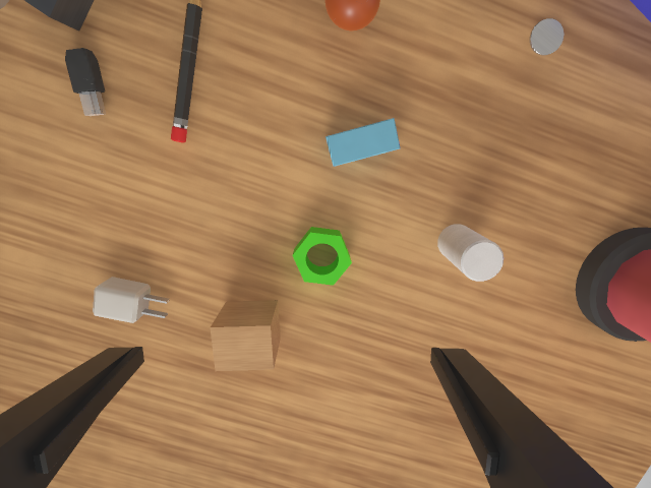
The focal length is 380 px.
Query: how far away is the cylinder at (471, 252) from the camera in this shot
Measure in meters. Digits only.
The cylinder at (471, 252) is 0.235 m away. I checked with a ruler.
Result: 0.235
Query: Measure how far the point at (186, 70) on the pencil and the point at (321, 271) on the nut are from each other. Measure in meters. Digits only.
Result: 0.162
